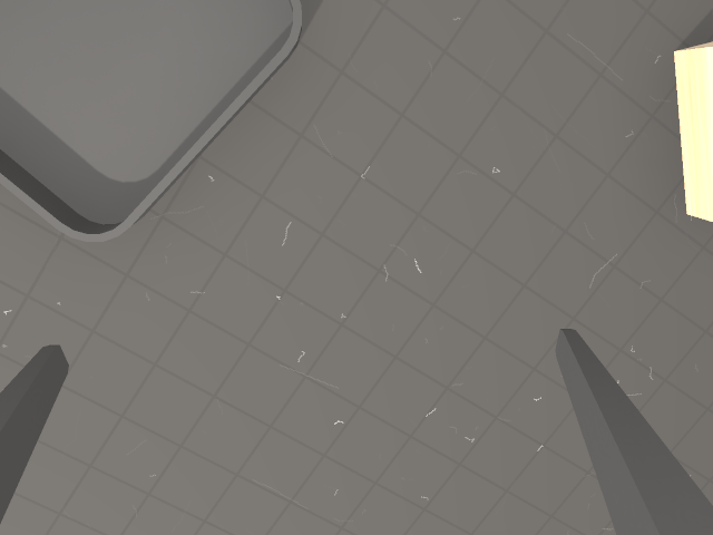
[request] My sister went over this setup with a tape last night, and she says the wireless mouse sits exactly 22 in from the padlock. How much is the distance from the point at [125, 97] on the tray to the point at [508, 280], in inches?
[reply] They're about 8 in apart.
